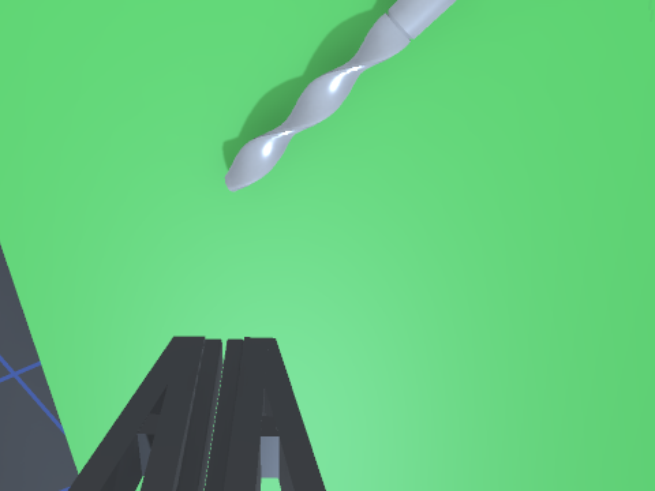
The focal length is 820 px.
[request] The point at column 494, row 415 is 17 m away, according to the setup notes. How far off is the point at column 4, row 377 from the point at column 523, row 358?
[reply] 10.1 cm
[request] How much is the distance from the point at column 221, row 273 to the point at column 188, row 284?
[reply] 0.6 cm
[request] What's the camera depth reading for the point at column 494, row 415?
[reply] That 17 m doesn't fit this picture. I'd estimate 17 cm.
